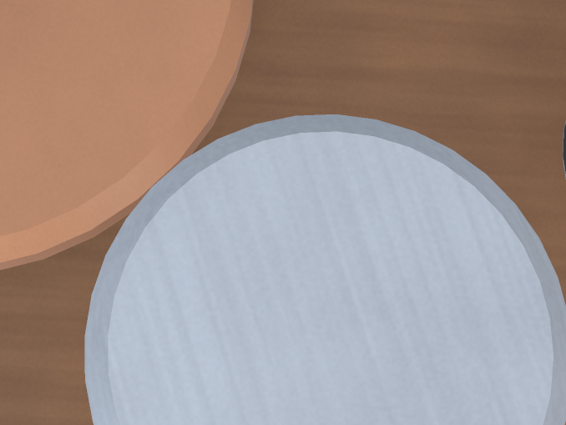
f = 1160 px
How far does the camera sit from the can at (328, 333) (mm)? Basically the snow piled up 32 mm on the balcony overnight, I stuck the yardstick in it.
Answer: 173
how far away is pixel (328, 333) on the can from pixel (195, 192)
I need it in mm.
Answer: 29
